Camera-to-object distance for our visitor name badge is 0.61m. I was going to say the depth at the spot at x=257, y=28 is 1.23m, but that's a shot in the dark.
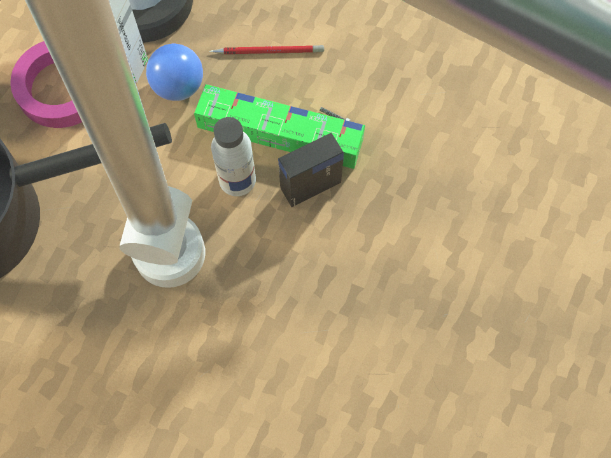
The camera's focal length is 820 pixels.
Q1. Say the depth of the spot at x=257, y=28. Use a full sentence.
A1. The scene depth at the spot at x=257, y=28 is 1.04m.

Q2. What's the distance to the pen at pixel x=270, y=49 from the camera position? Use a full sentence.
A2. In camera coordinates, the pen at pixel x=270, y=49 has a depth of 1.02m.

